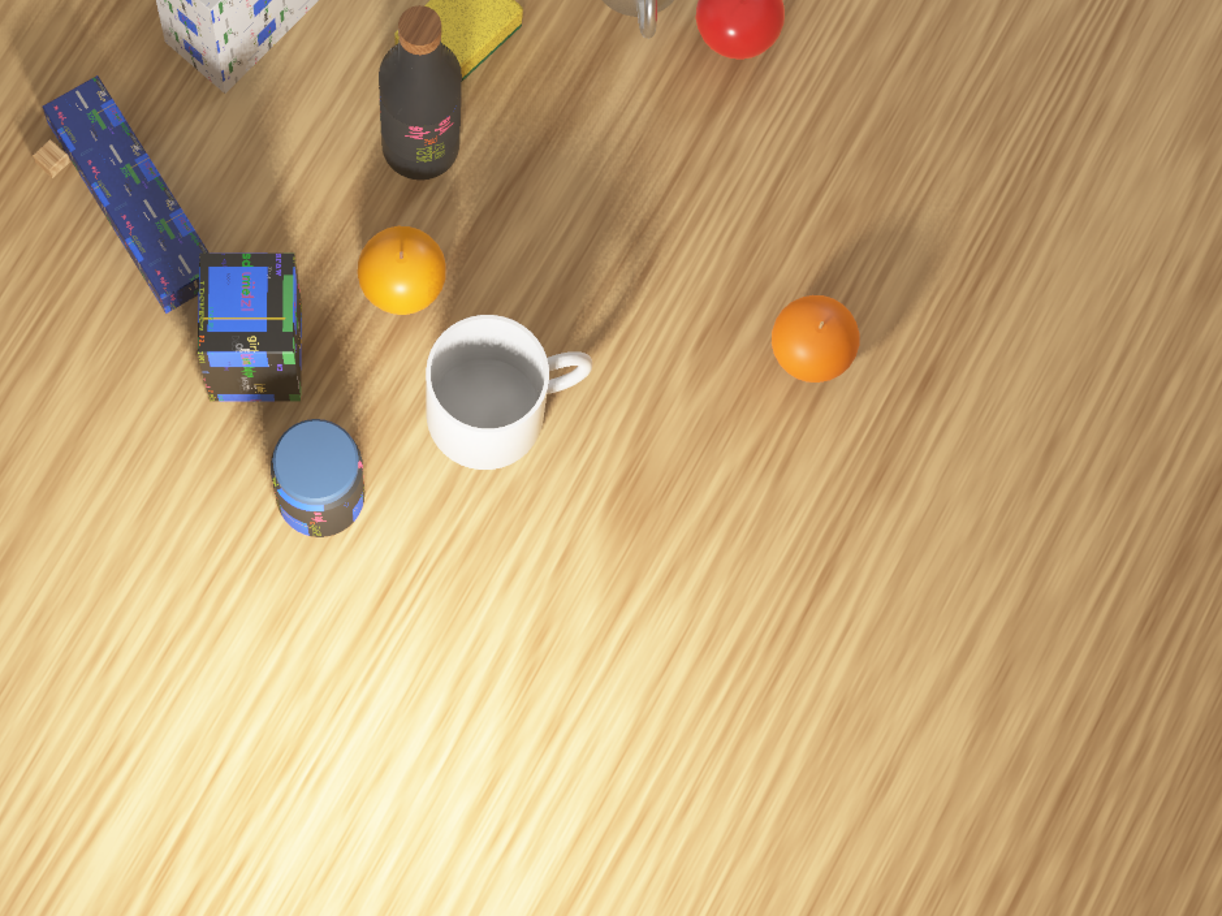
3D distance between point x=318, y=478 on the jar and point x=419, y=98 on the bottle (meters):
0.28
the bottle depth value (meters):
2.14
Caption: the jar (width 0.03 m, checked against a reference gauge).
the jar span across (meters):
0.03
